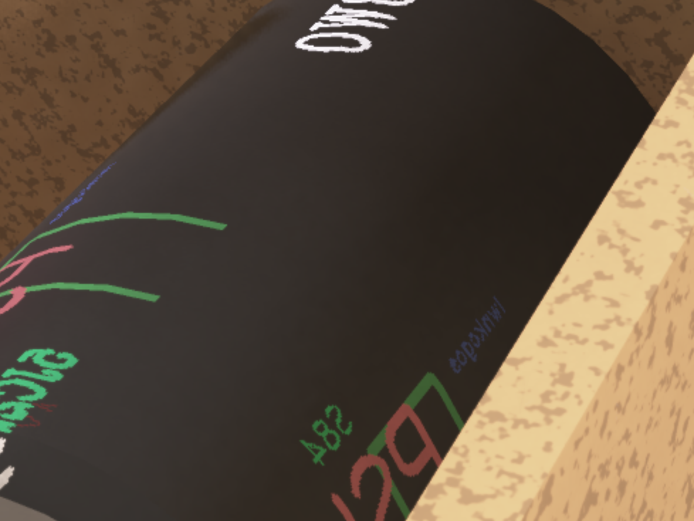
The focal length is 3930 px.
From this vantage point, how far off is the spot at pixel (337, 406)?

0.435 metres.

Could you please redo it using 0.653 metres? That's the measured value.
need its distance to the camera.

0.653 metres.

